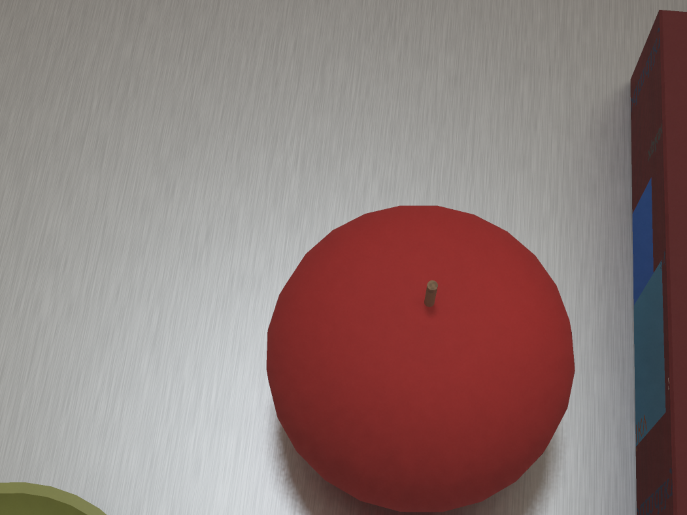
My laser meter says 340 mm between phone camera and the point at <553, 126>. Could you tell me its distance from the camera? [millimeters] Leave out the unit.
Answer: 340
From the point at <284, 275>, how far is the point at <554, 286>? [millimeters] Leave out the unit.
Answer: 85
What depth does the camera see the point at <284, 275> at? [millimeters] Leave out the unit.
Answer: 319
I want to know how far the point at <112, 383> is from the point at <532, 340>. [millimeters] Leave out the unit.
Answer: 119
